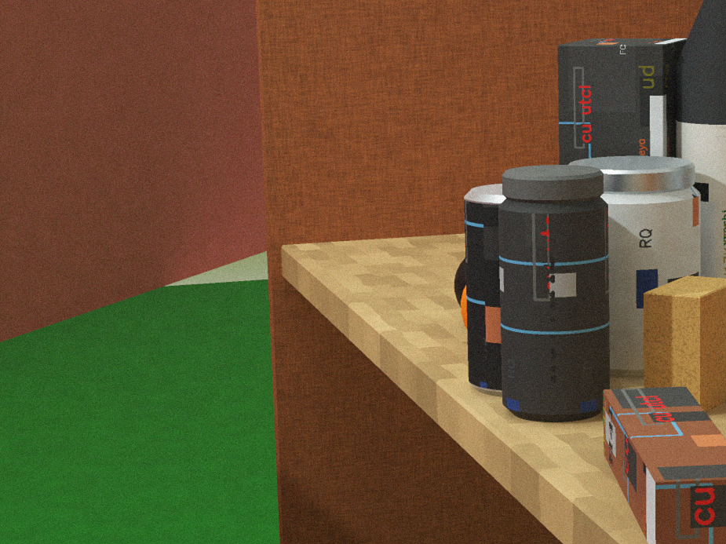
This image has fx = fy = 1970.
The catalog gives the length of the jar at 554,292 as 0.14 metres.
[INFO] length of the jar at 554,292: 0.14 metres
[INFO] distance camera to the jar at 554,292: 1.063 metres
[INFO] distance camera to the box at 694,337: 1.083 metres
